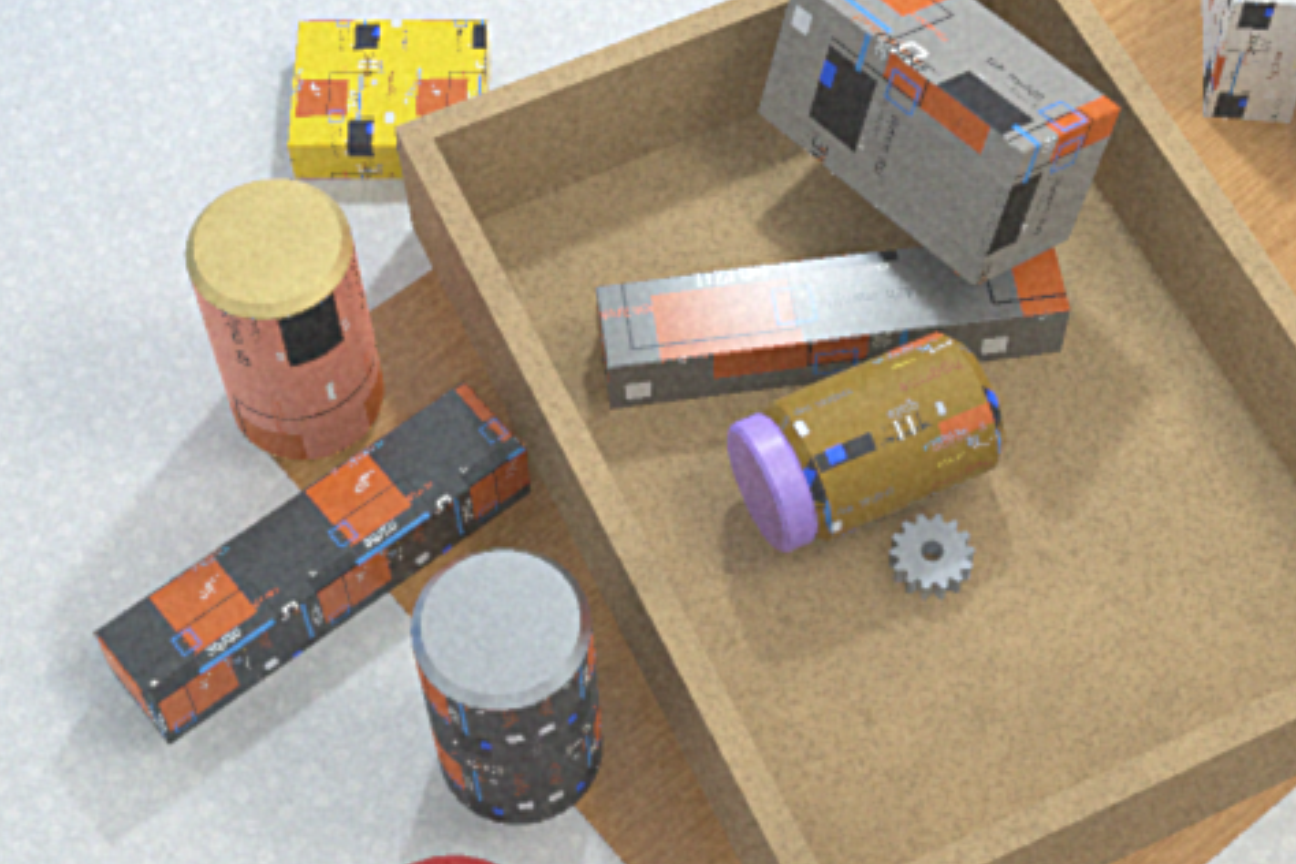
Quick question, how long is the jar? approx. 111 millimeters
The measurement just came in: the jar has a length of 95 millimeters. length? 95 millimeters
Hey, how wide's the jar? approx. 51 millimeters
